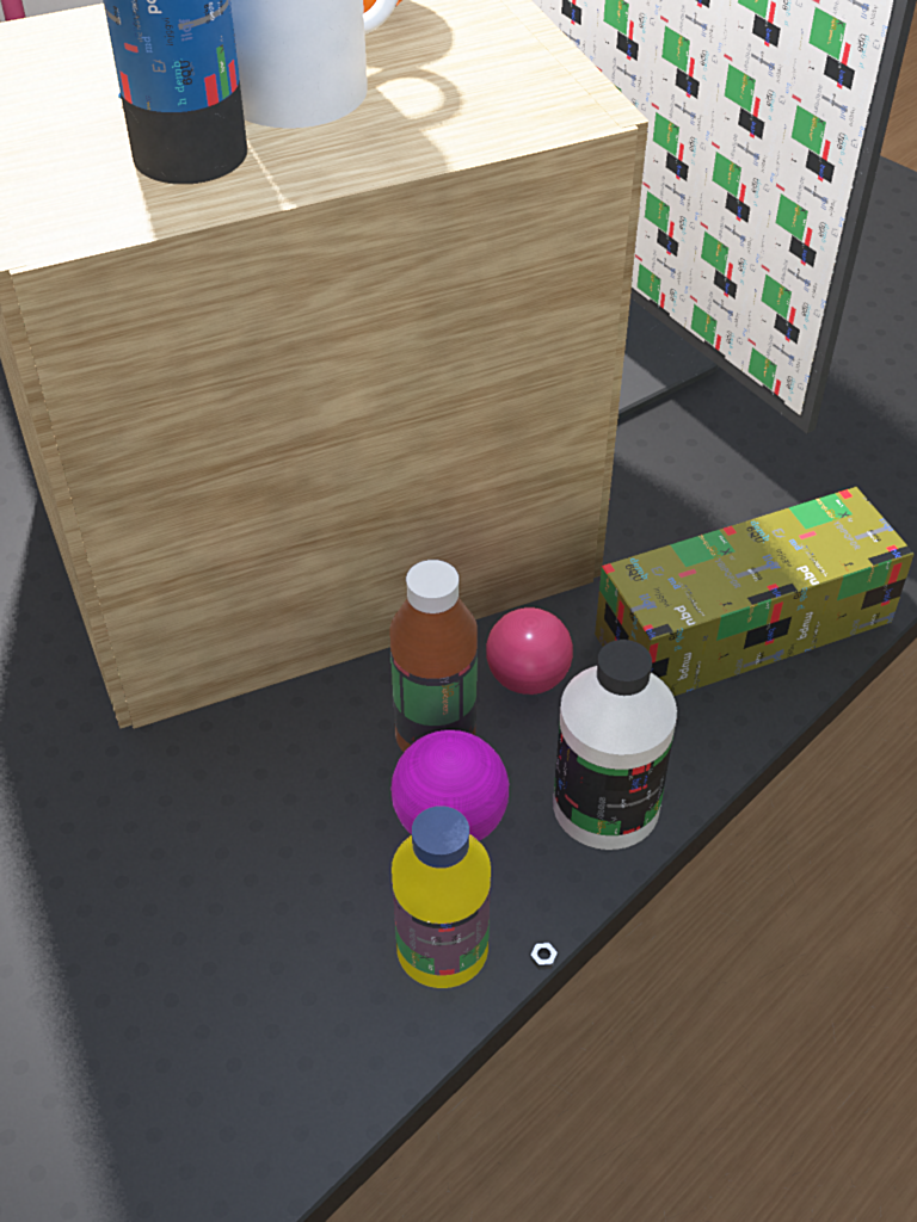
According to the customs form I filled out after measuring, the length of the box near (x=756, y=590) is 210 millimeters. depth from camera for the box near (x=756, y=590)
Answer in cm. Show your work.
Real span ≈ 21.0 cm, as given
Opposite edges: (600, 642), (908, 546)
Span in the image = √((908 - 600)² + (642 - 546)²) = 323 px
Focal length ≈ 1480 px
Depth = focal length × real span / span in the image = 1480 × 21.0 / 323 = 96.2 cm
